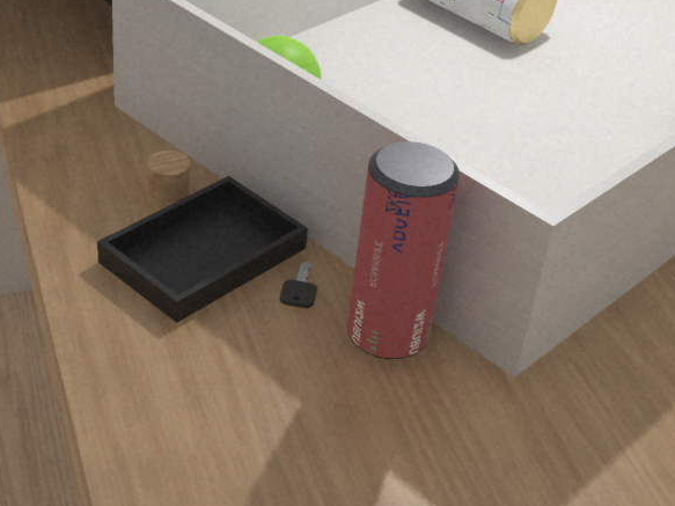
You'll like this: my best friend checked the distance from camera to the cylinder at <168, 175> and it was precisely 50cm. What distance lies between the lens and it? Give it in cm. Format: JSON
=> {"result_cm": 50}
